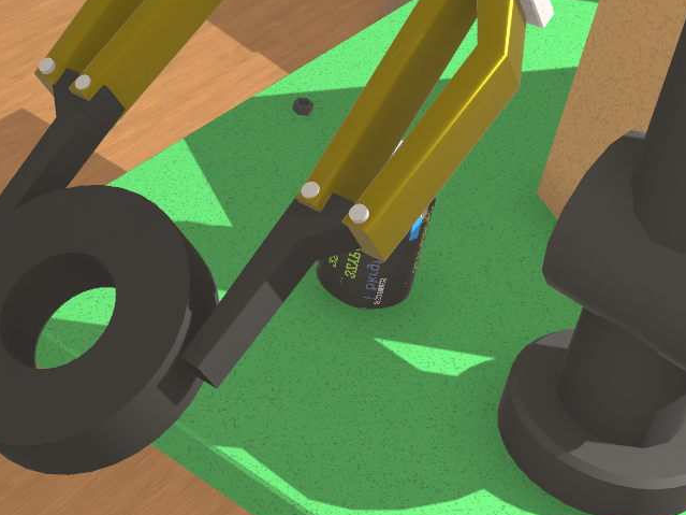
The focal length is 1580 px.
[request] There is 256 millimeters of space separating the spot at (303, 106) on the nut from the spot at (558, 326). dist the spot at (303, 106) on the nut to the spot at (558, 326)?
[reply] The spot at (303, 106) on the nut and the spot at (558, 326) are 256 millimeters apart.
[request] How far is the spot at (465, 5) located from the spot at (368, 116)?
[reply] A string stretched from the spot at (465, 5) to the spot at (368, 116) would measure 43 millimeters.
